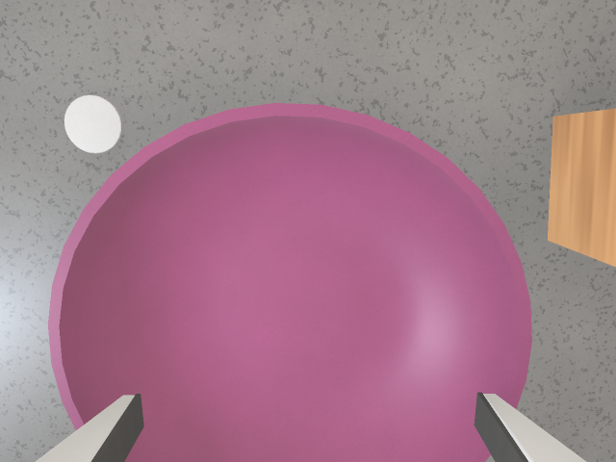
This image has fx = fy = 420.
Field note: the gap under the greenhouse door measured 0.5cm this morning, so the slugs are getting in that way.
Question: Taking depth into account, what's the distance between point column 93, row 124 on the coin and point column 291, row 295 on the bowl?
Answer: Looks like 8.5cm.

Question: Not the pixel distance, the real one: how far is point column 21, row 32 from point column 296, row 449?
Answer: ~16.3cm

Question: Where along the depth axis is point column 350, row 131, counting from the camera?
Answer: Looks like 11cm.

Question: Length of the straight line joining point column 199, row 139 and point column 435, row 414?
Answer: ~11.2cm

